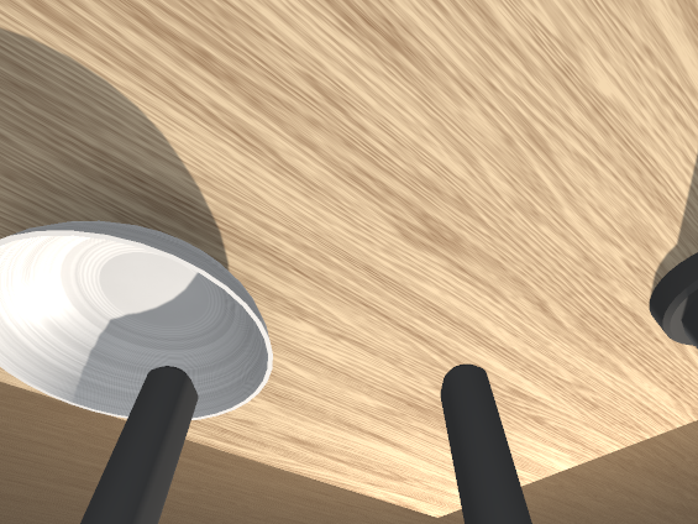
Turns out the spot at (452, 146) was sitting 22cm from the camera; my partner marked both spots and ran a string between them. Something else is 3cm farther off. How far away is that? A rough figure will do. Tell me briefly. That would be 25cm.
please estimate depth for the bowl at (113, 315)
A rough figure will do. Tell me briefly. The depth is 30cm.
